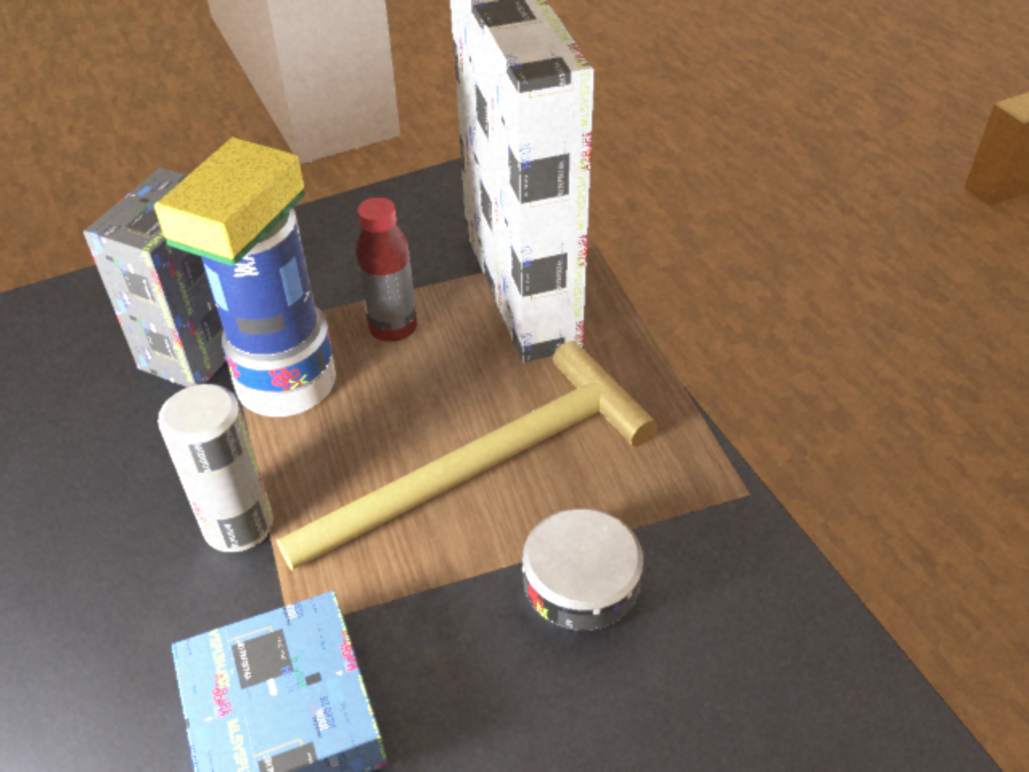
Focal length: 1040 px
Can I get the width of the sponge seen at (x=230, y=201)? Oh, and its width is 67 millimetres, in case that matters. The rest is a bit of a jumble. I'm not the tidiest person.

67 millimetres

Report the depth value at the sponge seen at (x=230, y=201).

719 millimetres

